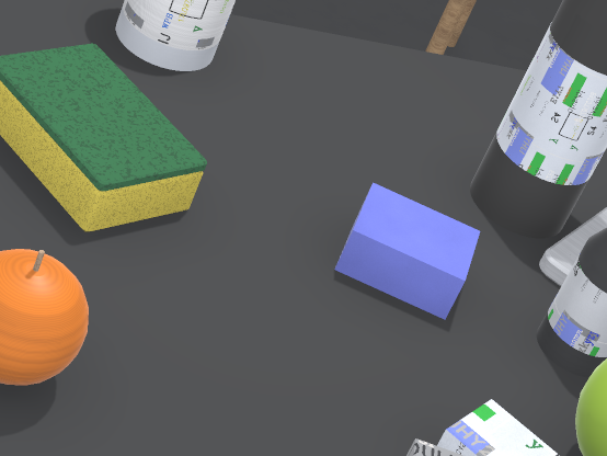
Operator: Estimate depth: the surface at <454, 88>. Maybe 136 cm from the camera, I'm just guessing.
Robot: 115 cm
